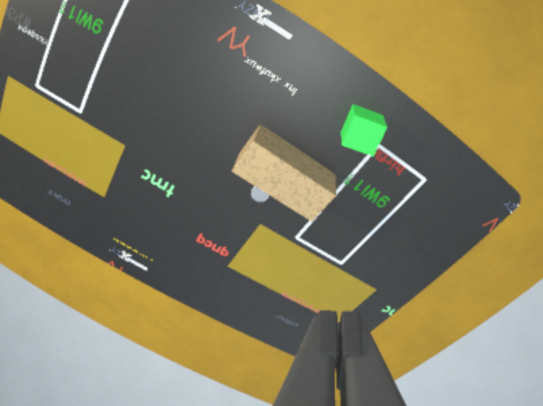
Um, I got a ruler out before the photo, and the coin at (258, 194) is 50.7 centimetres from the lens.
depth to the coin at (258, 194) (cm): 50.7
